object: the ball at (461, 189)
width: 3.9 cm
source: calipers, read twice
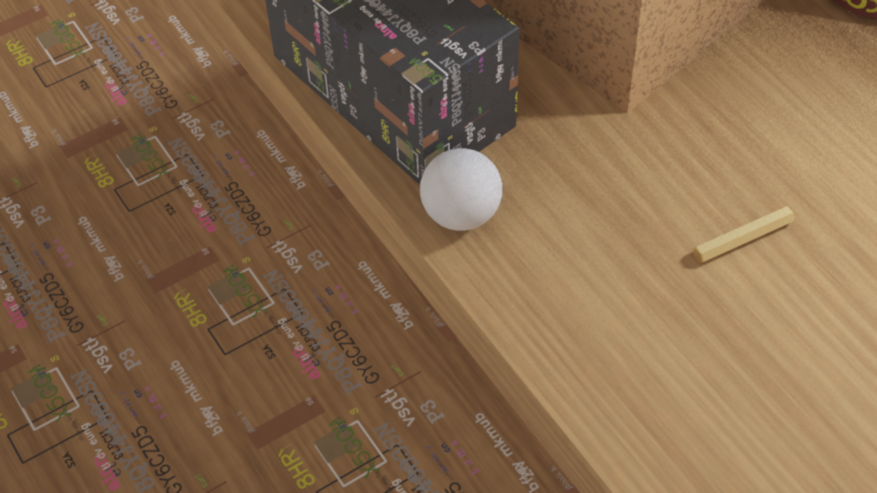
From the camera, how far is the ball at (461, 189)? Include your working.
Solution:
True size = 3.9 cm (from the question)
Endpoints: (432, 218), (489, 161)
Size in pixels = √((489 − 432)² + (218 − 161)²) = 81 px
Focal length ≈ 1450 px
Depth = focal length × true size ÷ size in pixels = 1450 × 3.9 ÷ 81 = 69.8 cm
